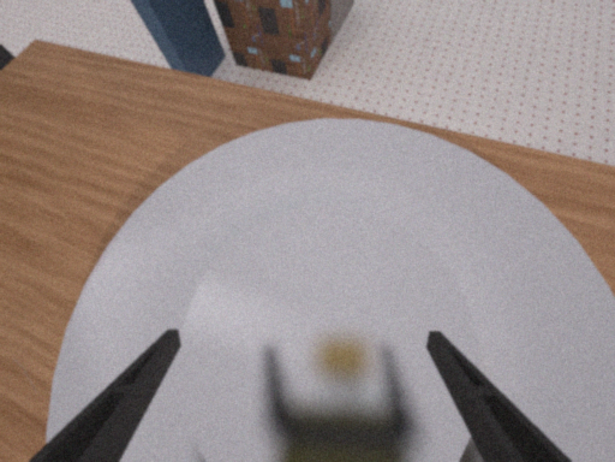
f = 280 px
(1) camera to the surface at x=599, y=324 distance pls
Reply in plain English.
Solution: Along the camera's viewing axis, the surface at x=599, y=324 is 12.6cm out.
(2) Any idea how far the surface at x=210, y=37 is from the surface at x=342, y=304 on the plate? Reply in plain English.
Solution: Taking depth into account, the surface at x=342, y=304 on the plate and the surface at x=210, y=37 are 175cm apart.
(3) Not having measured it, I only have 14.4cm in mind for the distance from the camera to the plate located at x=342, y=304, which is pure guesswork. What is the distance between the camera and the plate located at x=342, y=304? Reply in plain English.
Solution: The depth at the plate located at x=342, y=304 is 15.4cm.
